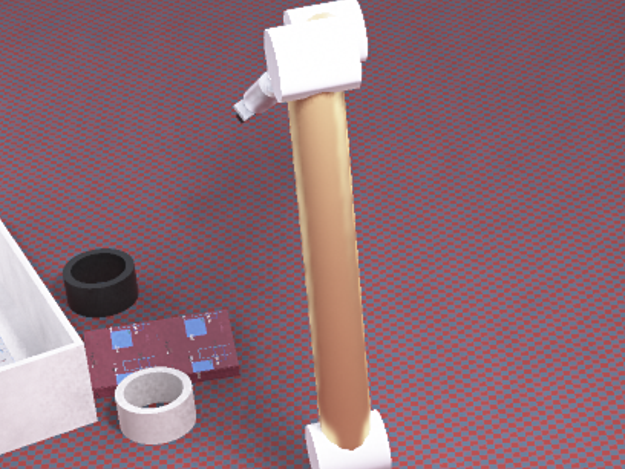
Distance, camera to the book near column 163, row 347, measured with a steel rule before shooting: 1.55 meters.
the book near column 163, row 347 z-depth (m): 1.55
